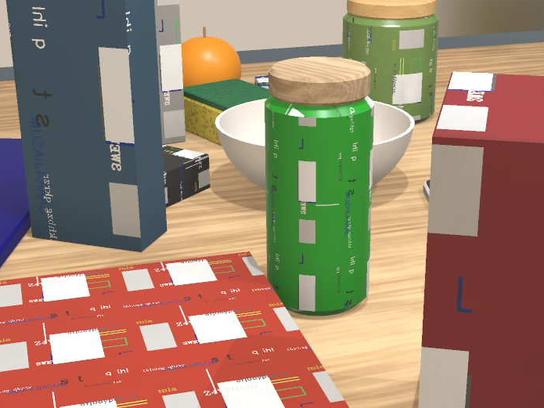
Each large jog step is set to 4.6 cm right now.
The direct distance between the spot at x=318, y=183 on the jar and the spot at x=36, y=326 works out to 16.6 cm.
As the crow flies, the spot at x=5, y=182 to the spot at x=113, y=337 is 29 cm.
